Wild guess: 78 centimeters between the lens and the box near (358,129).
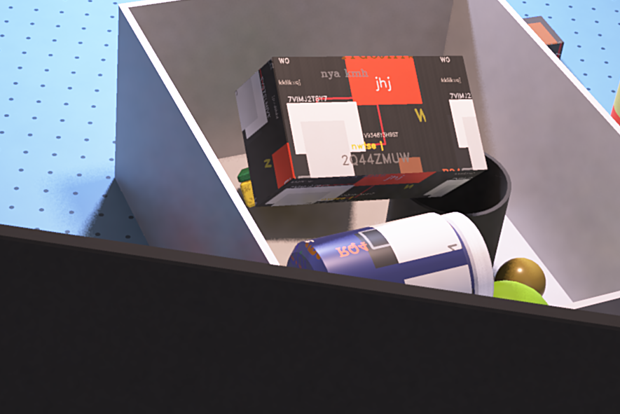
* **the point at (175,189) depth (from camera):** 111.6 centimeters
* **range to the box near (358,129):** 104.8 centimeters
